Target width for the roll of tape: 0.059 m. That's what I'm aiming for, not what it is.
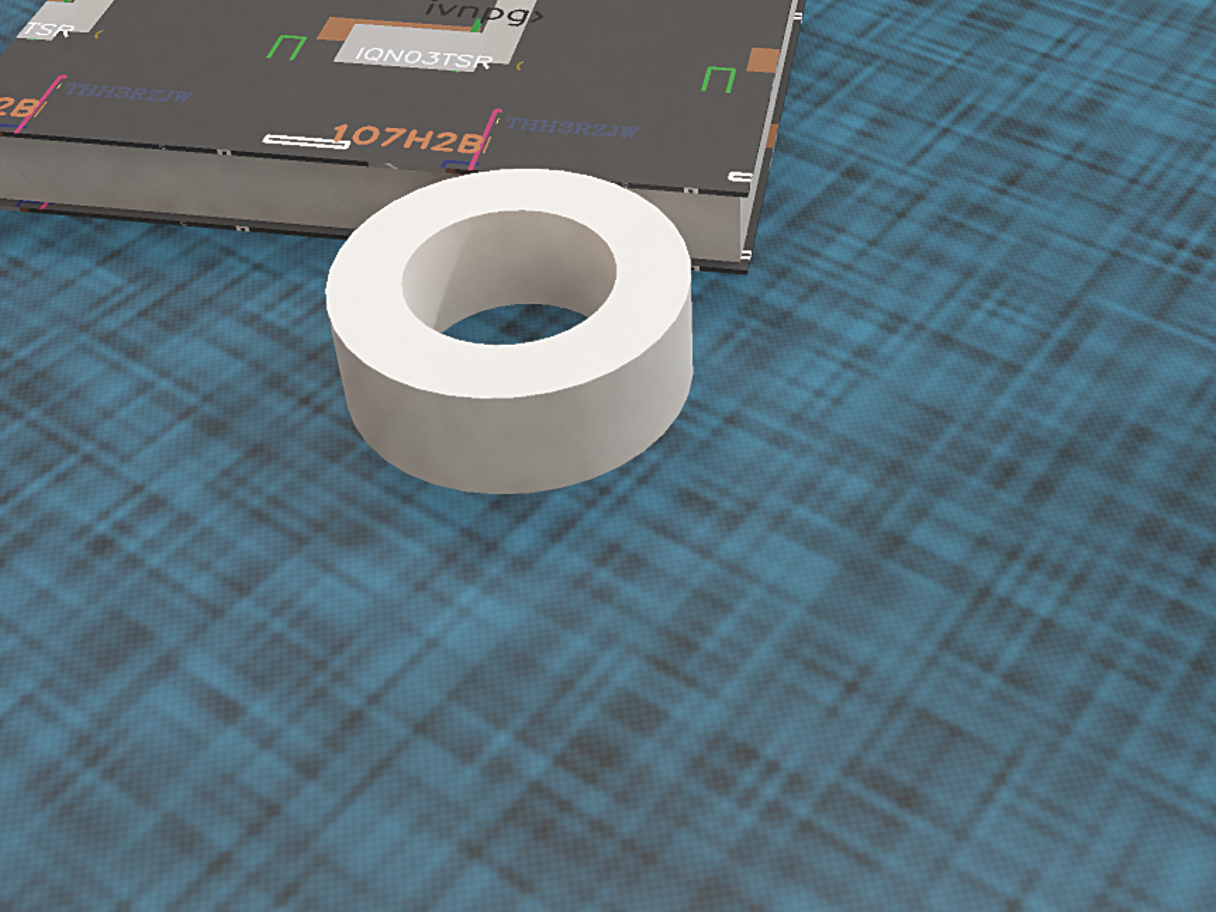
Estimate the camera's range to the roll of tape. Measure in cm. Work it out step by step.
True span ≈ 5.2 cm
Edges: (332, 331), (691, 331)
Span in pixels = 691 - 332 = 359 px
Focal length ≈ 1710 px
Depth = focal length × true span / span in pixels = 1710 × 5.2 / 359 = 24.8 cm
